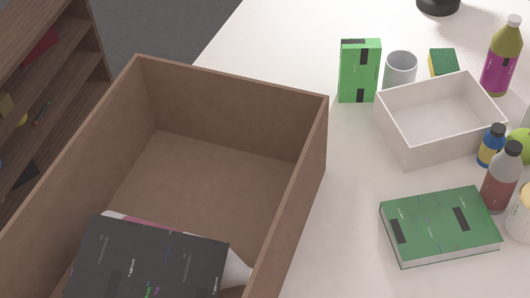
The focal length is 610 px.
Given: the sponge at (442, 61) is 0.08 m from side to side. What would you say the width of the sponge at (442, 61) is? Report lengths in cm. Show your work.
Real size ≈ 8.0 cm (given)
There's nothing to calculate: the width is 8.0 cm.
